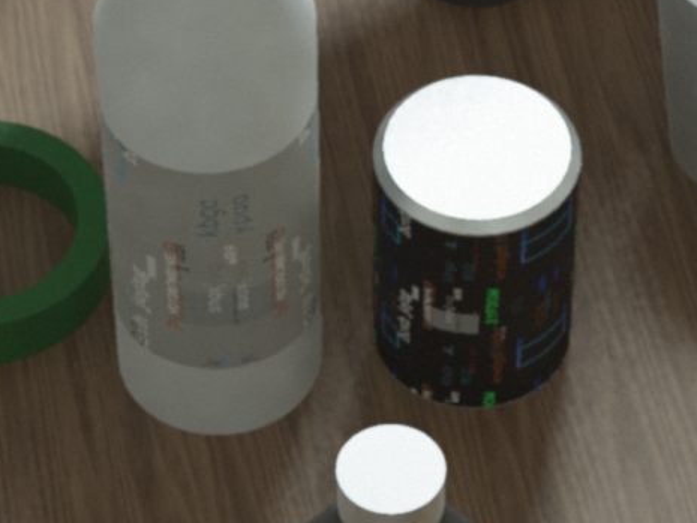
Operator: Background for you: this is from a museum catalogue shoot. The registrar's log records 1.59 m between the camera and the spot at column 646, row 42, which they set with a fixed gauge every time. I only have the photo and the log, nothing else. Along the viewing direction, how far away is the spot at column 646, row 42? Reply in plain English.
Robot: The answer is 1.59 m.
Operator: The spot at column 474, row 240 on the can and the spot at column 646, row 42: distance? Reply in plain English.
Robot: 0.21 m
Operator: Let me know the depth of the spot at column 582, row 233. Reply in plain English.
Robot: 1.53 m from the camera.
